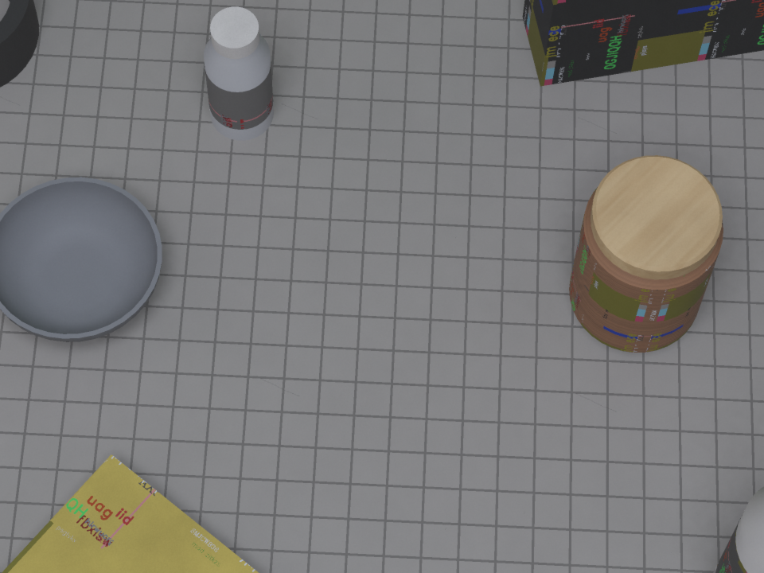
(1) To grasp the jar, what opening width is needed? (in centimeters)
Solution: 8 centimetres
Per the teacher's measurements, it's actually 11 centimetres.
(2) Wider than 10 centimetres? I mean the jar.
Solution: yep
